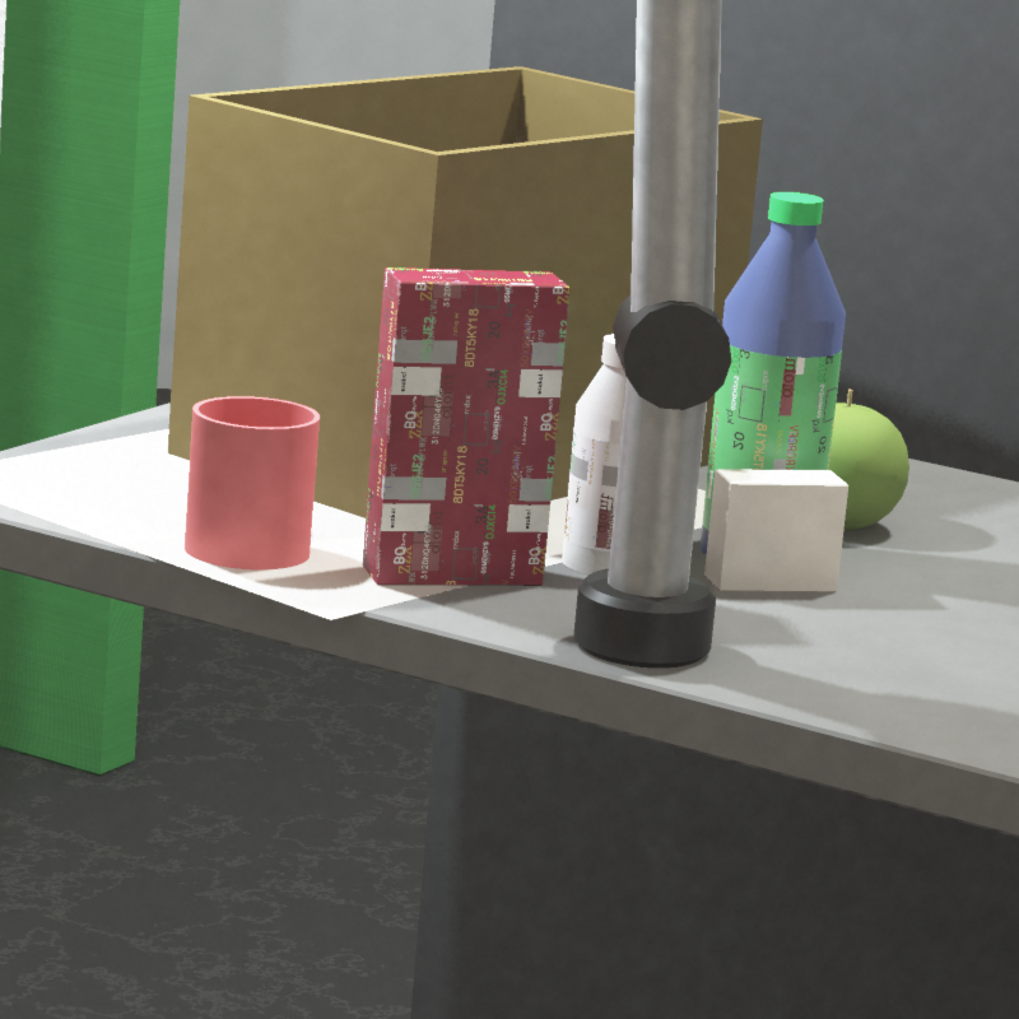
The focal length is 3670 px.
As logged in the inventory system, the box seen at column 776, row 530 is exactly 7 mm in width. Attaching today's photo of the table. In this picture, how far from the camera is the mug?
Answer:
Around 200 centimetres.
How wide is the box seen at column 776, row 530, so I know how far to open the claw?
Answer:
7 mm can't be right. It looks like about 7 centimetres.
